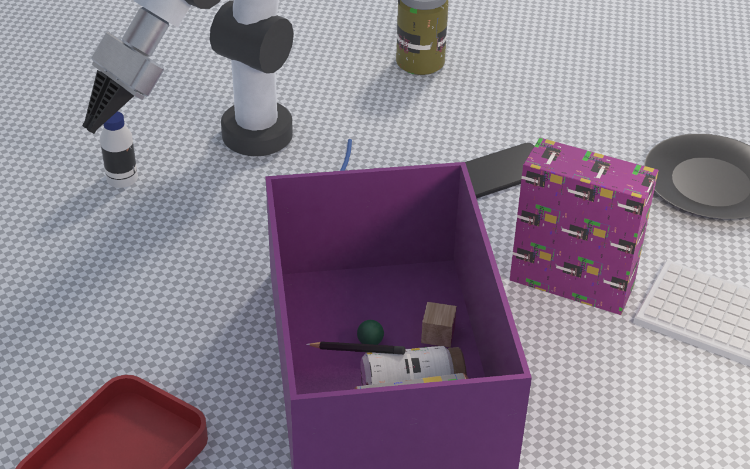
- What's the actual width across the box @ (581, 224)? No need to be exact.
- Around 16 centimetres, I'd say.
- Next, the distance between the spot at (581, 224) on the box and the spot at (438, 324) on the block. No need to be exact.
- Estimated: 22 centimetres.
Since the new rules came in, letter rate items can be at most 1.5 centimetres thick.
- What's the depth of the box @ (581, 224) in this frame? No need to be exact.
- Approximately 159 centimetres.
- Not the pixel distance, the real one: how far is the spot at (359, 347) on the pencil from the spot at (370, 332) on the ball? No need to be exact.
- Somewhere around 8 centimetres.
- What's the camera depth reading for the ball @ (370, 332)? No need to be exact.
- Depth: 158 centimetres.
